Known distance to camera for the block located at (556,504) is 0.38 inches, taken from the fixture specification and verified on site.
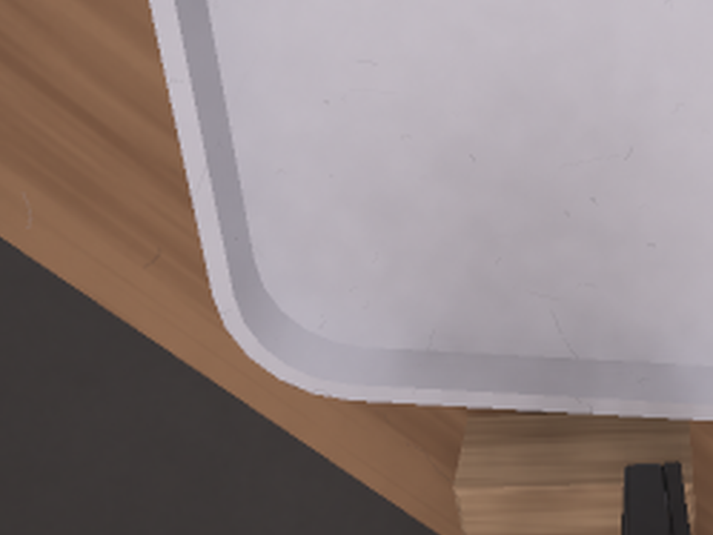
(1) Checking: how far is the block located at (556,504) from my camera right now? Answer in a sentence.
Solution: About 8.4 inches, going by the photo. Is 0.38 inches a typo?
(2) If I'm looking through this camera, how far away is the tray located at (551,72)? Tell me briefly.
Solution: Looks like 7.3 inches.
